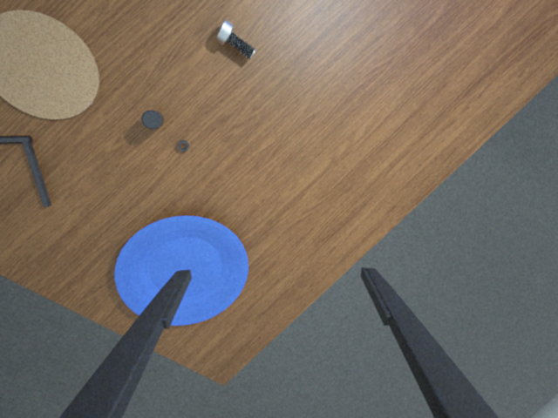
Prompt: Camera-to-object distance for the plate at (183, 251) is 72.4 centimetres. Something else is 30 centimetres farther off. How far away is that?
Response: 102.4 centimetres.

